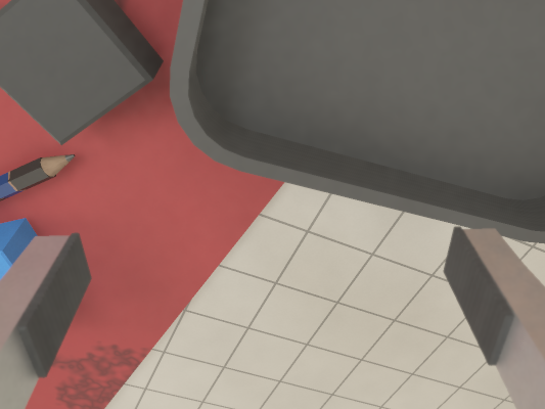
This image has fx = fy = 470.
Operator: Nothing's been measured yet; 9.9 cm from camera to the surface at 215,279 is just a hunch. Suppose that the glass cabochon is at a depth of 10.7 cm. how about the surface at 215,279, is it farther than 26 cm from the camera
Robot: no
